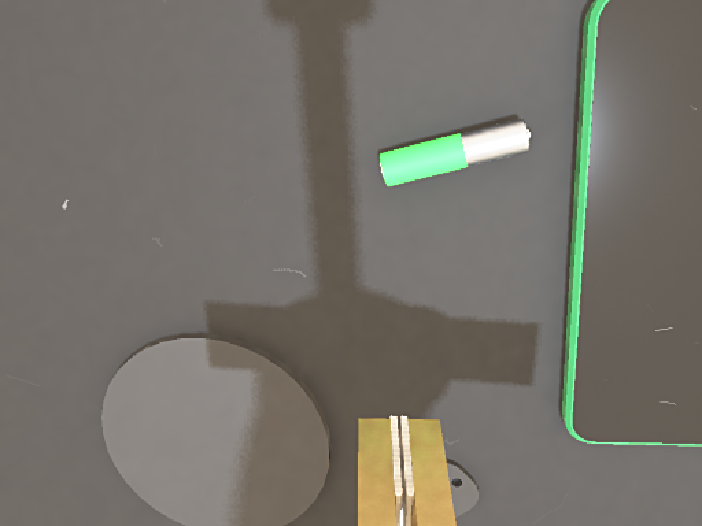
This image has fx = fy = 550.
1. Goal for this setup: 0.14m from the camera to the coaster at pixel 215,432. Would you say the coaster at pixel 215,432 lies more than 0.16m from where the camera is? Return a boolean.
true
